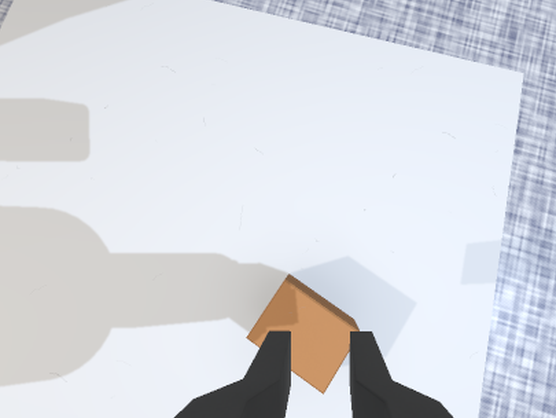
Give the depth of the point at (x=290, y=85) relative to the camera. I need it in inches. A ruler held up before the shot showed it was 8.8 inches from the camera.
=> 8.8 inches
